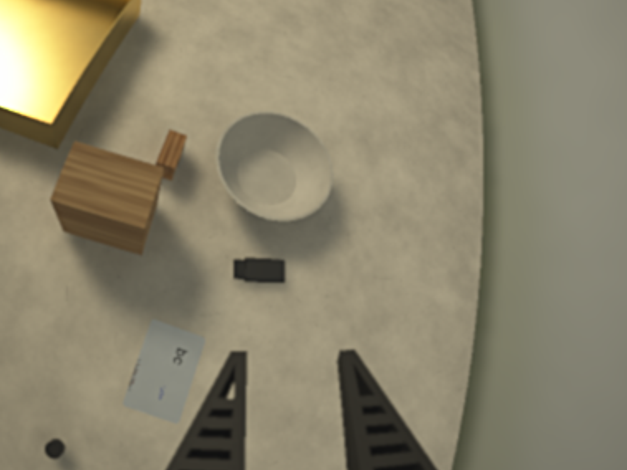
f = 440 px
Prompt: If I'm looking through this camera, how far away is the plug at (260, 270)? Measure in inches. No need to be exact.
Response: 17

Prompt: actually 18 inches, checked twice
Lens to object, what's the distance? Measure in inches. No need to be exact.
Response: 18

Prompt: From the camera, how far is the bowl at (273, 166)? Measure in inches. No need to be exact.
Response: 20

